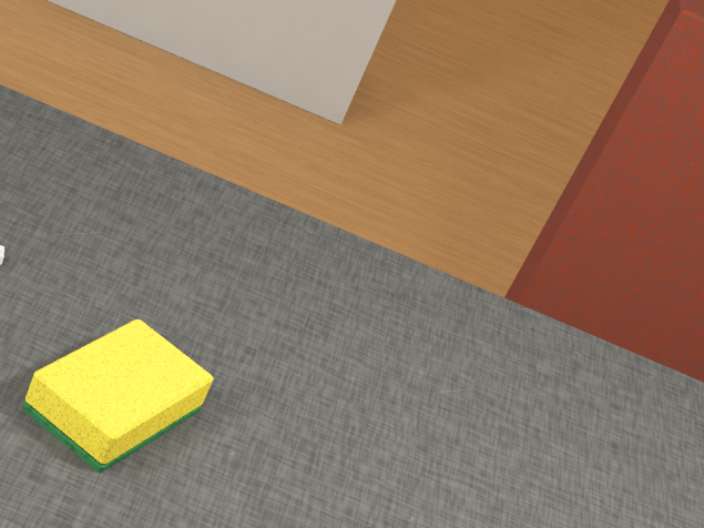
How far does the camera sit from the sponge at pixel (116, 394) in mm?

941 millimeters

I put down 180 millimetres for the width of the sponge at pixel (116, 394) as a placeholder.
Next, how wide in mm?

69 millimeters

